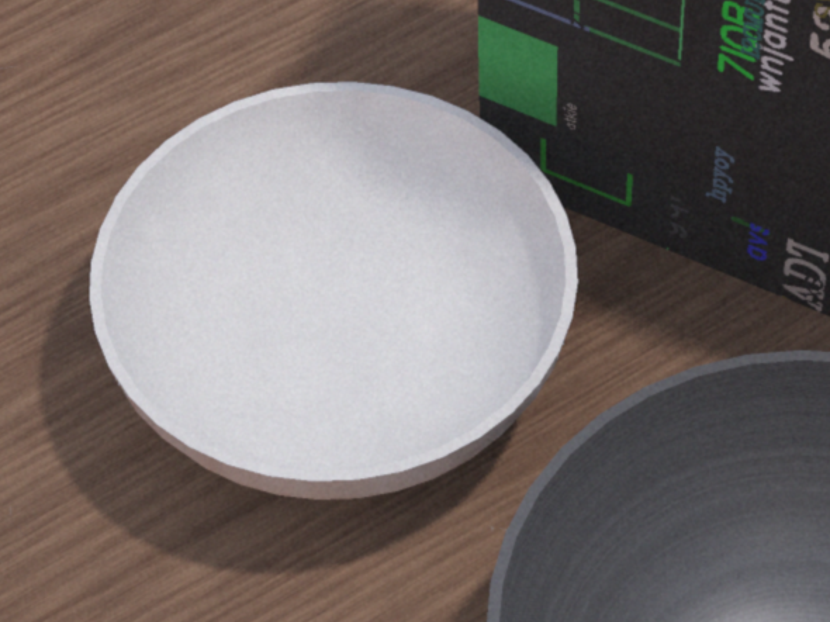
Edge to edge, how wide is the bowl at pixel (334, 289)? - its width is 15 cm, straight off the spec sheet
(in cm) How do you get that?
Real span: about 15.0 cm (given)
So the width is 15.0 cm.
